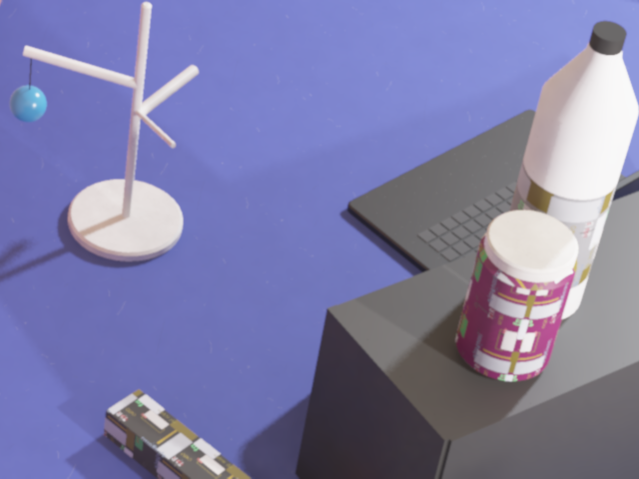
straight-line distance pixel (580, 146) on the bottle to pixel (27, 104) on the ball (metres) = 0.67
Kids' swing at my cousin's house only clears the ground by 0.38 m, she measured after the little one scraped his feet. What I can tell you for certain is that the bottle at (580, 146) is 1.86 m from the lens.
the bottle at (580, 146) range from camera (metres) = 1.86
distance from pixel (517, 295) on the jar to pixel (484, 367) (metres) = 0.1
